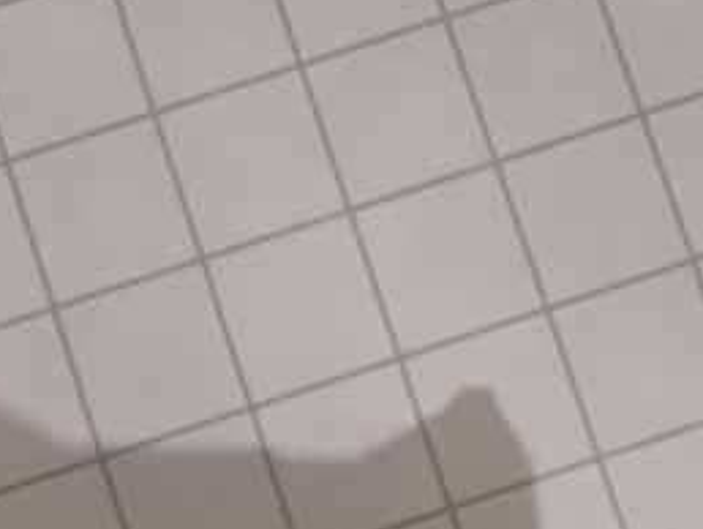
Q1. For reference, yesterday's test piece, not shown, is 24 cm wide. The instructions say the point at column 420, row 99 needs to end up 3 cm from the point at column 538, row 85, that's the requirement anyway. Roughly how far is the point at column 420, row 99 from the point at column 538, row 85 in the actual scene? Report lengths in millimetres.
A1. 24 millimeters

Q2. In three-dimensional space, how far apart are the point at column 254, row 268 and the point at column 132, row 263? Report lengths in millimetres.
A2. 25 millimeters

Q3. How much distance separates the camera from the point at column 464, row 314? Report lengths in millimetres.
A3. 195 millimeters

